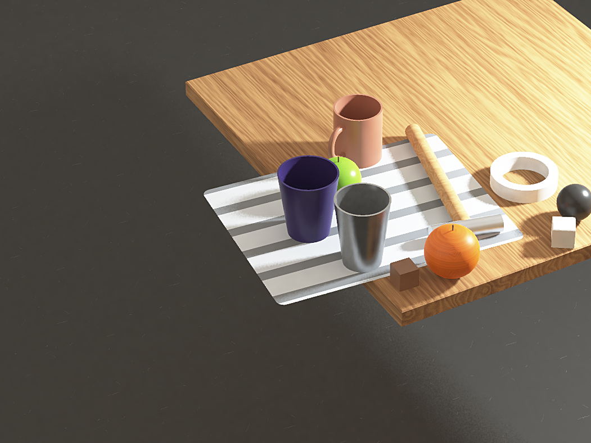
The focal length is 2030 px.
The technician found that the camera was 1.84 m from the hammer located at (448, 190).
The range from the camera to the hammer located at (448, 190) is 1.84 m.
